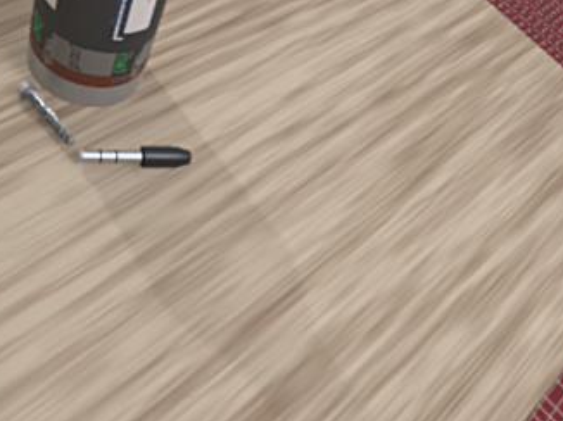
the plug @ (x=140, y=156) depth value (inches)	15
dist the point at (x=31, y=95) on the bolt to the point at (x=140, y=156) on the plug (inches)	2
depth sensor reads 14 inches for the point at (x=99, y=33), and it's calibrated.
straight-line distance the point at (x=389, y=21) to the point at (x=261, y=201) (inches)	7
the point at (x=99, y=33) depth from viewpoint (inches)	14
